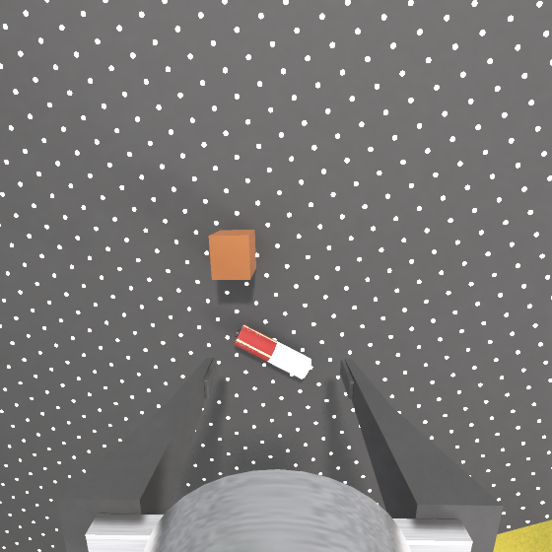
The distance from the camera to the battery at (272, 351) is 19.3 centimetres.
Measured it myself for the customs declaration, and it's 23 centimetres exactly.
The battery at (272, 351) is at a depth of 23 centimetres.
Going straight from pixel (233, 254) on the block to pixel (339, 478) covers 22.6 centimetres.
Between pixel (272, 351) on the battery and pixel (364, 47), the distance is 20.9 centimetres.
